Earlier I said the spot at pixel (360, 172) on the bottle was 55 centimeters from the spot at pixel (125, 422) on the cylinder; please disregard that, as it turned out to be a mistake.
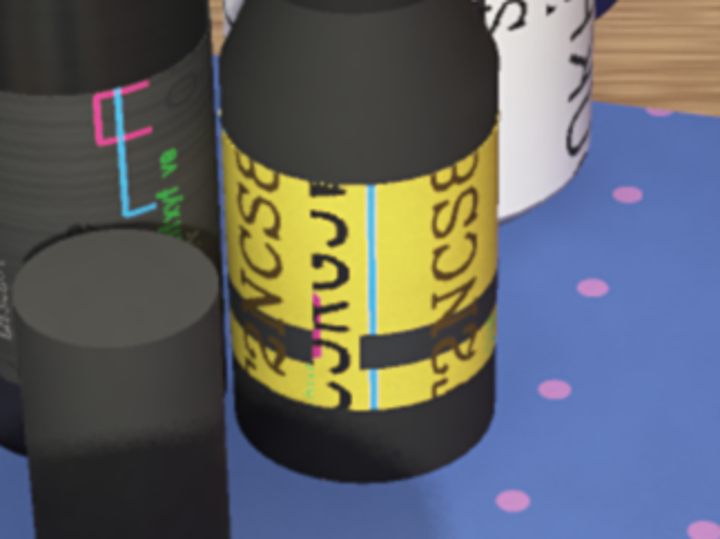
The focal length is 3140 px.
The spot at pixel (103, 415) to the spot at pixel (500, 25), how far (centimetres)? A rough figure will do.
12 centimeters.
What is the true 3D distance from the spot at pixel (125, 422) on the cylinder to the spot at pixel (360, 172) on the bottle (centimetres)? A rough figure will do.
5 centimeters.
